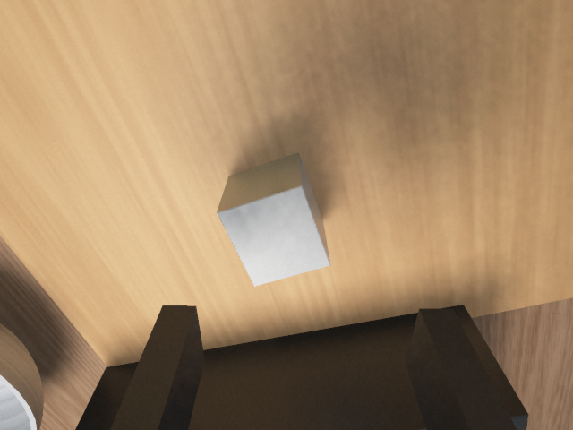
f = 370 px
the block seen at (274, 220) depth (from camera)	14.1cm
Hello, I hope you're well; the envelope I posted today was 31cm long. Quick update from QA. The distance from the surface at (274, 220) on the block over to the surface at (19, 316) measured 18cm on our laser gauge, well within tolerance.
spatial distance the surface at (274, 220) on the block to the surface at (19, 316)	18cm
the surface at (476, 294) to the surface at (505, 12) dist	14.1cm
